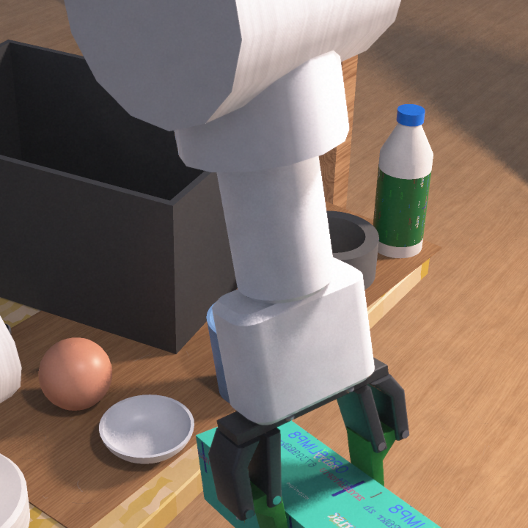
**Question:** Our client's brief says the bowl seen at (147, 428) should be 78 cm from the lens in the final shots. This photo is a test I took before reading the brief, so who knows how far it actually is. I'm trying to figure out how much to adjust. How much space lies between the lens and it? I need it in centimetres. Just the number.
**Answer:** 97.4

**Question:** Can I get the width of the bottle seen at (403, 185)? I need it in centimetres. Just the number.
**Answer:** 5.8

